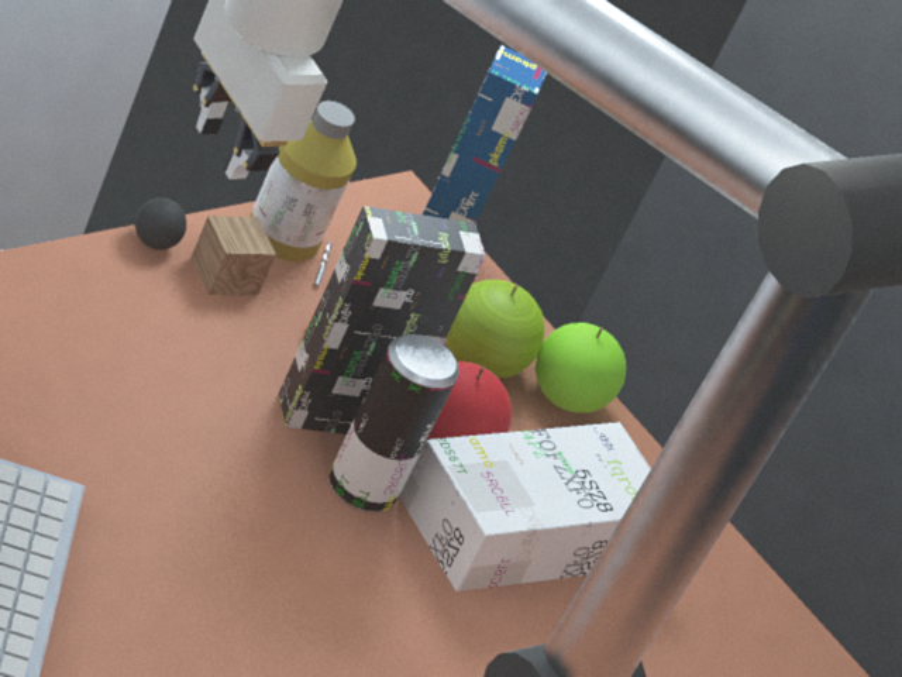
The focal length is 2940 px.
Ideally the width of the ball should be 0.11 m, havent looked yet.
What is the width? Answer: Around 0.04 m.
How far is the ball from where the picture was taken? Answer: Around 2.23 m.
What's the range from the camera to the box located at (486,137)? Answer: Around 2.31 m.
